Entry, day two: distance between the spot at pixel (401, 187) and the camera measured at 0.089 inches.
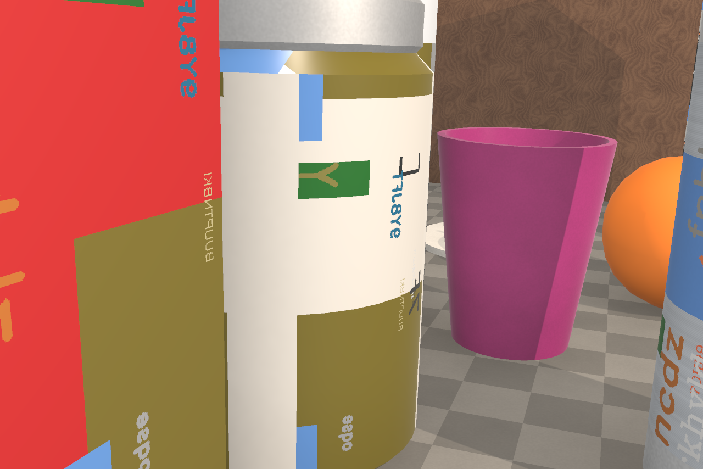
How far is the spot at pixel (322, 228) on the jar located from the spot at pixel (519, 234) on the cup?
I get 4.8 inches.

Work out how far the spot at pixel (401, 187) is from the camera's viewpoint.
0.089 inches can't be right. It looks like about 7.7 inches.

